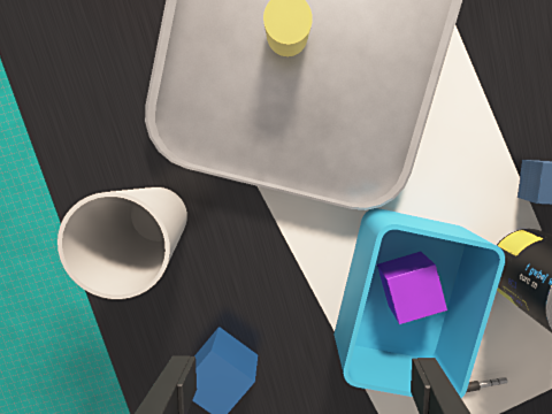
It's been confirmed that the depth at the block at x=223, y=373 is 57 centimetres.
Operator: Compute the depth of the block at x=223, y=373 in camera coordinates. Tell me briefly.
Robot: The distance from the camera to the block at x=223, y=373 is 57 centimetres.
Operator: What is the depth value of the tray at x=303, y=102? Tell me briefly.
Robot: The distance between the lens and the tray at x=303, y=102 is 57 centimetres.
